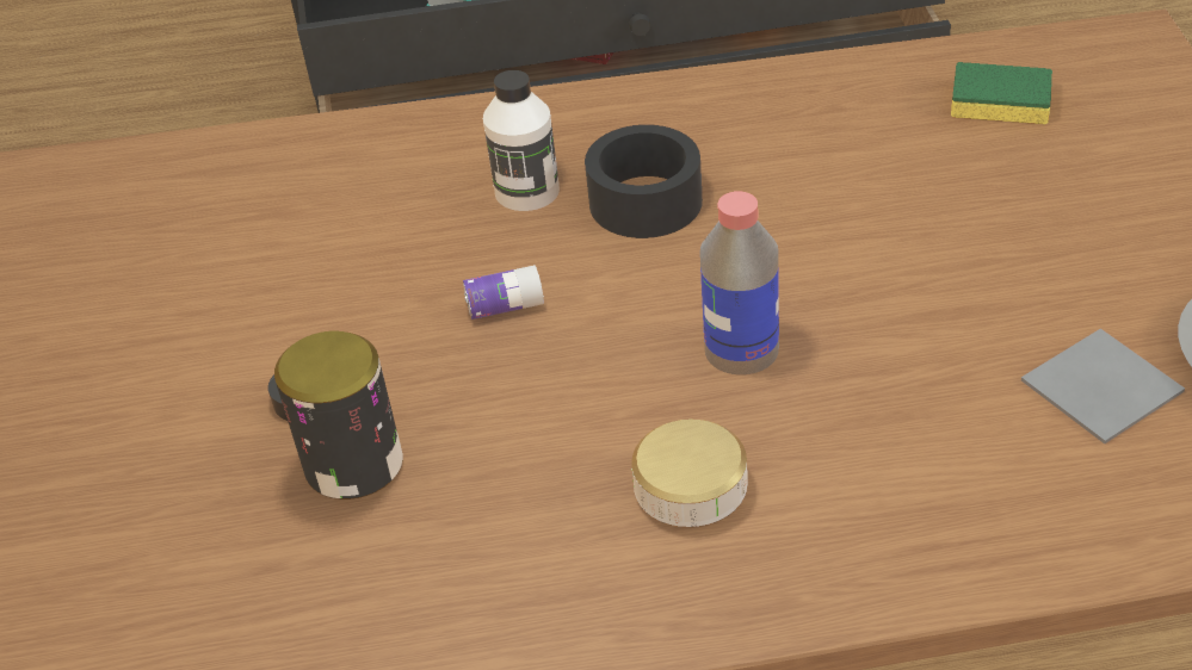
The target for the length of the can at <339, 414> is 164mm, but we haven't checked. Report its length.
Roughly 126mm at its longest.
